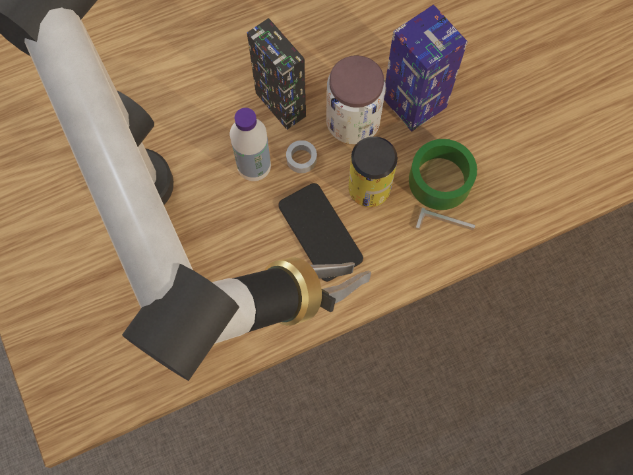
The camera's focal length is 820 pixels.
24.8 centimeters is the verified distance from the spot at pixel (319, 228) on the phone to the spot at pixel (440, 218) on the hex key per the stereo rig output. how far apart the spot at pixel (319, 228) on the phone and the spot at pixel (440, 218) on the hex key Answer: 24.8 centimeters
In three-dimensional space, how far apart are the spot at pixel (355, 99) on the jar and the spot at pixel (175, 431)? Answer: approximately 158.7 centimeters
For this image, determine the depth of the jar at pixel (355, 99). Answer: approximately 157.2 centimeters
